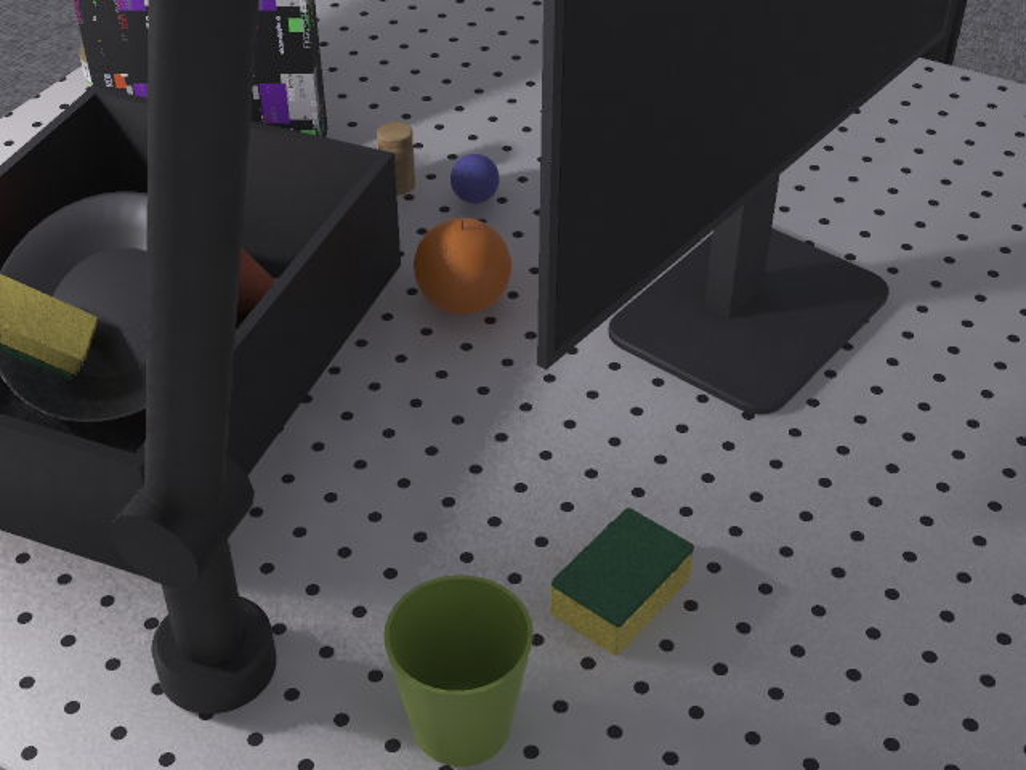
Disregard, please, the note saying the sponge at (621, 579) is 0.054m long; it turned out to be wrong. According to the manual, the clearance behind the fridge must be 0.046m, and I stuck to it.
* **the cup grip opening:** 0.085m
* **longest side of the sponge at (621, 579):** 0.097m
